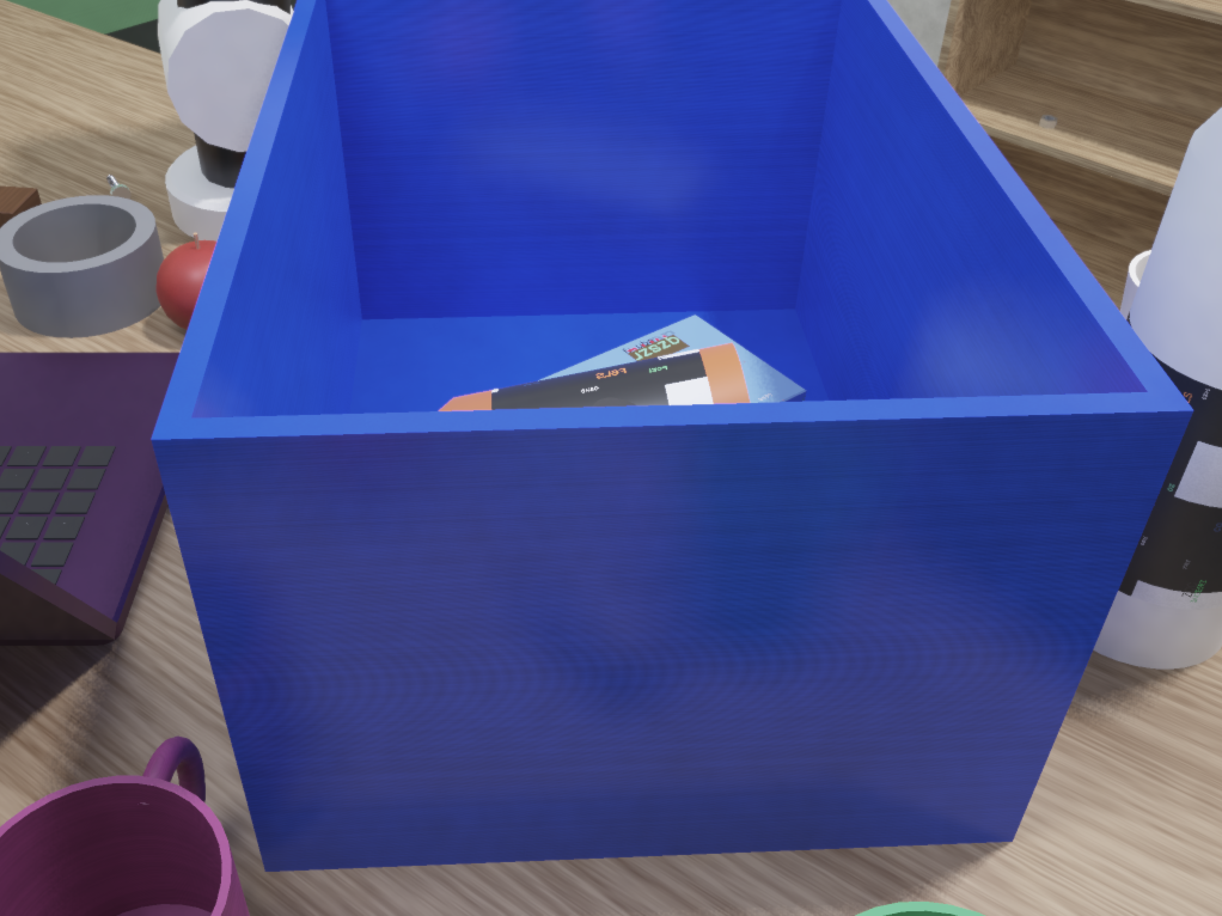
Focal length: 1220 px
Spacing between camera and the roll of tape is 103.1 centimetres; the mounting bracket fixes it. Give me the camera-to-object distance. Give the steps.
Depth = 103.1 cm, as given
No estimate is needed, so the answer is 103.1 cm.
